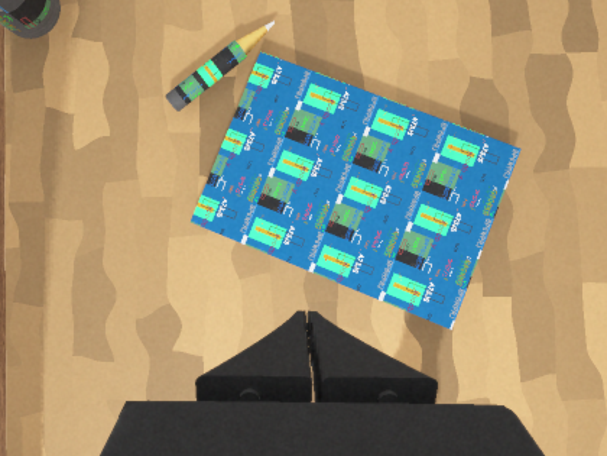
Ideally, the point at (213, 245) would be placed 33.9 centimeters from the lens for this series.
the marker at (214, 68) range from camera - 35.7 centimeters.
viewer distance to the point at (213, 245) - 37.1 centimeters.
